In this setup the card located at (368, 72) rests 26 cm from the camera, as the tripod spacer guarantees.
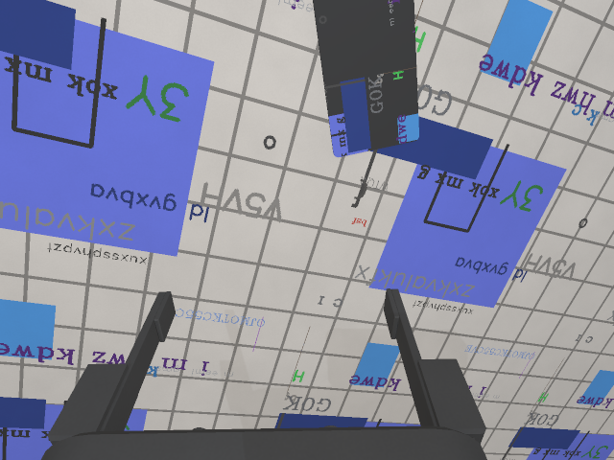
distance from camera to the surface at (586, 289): 38 cm.
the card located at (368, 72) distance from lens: 26 cm.
